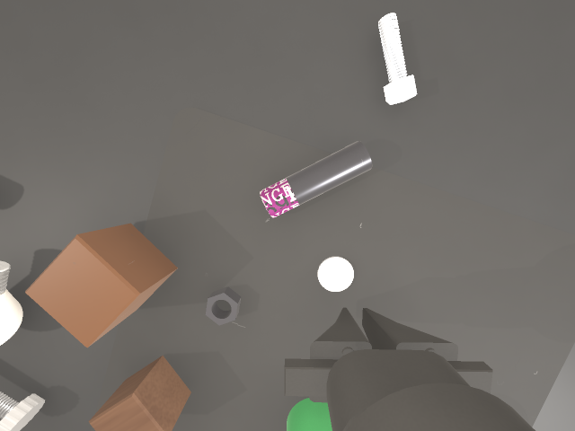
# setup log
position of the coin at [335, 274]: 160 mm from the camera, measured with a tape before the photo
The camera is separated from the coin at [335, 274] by 160 mm.
